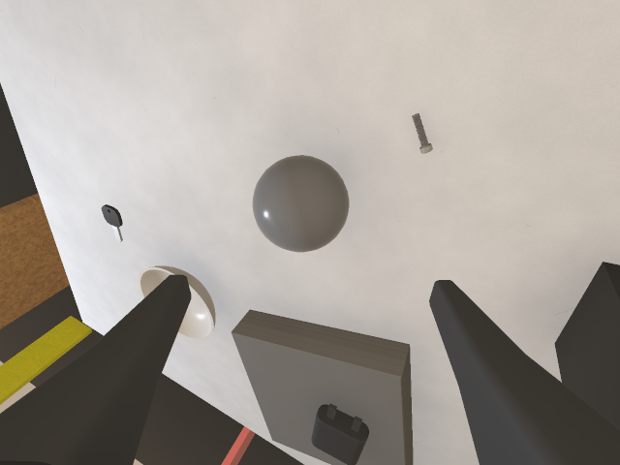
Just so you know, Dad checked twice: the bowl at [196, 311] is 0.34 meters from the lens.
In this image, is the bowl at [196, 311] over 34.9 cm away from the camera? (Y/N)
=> N
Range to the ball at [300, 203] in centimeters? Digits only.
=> 16
